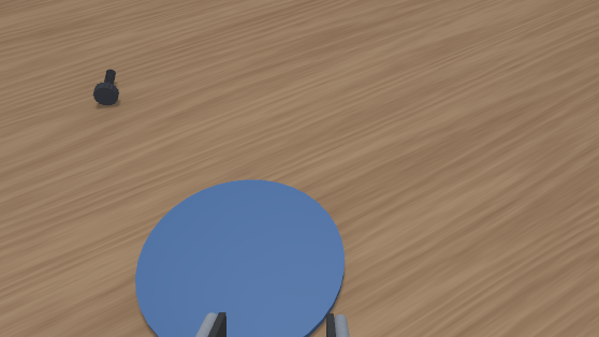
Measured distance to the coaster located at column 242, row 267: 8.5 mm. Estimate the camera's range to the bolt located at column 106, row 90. Approximately 292 mm.
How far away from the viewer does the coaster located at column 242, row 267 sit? About 212 mm, going by the photo. Is 8.5 mm a typo?
